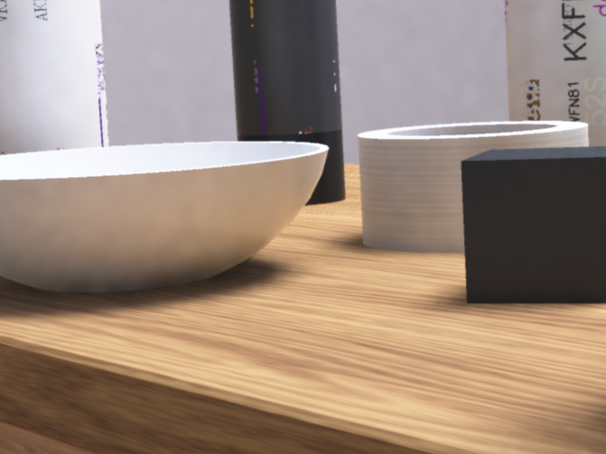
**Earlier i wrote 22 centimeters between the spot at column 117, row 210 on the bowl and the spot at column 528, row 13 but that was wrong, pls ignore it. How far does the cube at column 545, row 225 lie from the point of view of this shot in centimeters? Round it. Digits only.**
55

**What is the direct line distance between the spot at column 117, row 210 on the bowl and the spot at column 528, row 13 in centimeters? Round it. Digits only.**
32

